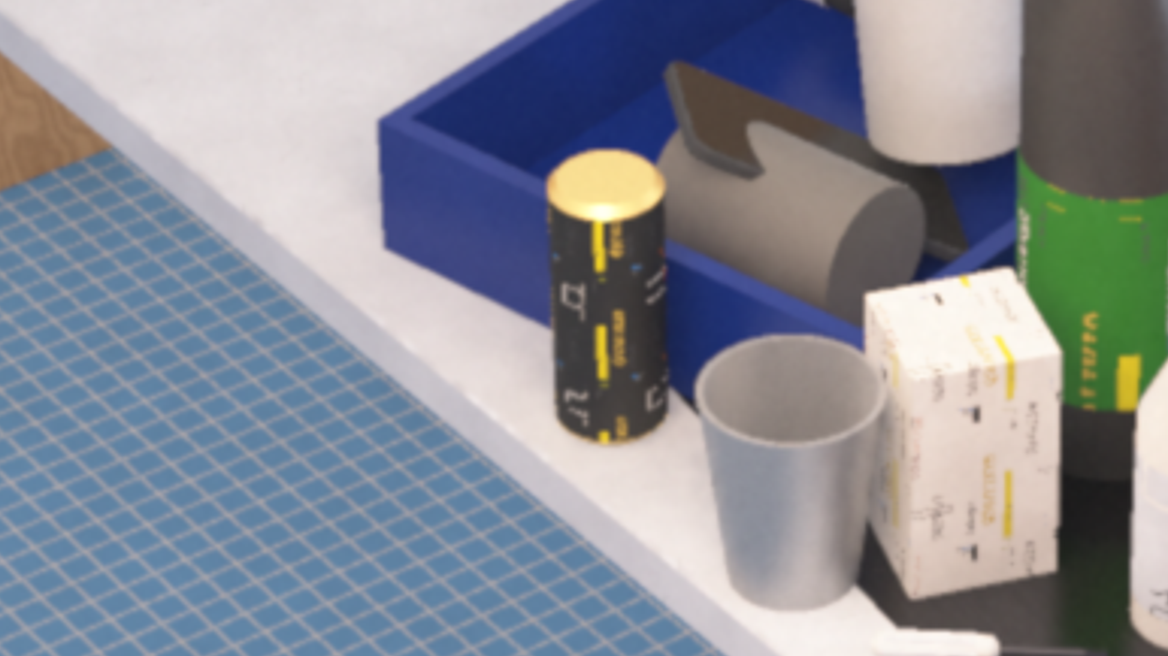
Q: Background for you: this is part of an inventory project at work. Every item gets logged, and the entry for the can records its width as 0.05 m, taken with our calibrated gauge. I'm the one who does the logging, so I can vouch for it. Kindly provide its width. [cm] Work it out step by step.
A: Actual size: about 5.0 cm (from the question)
No estimate is needed, so the answer is 5.0 cm.
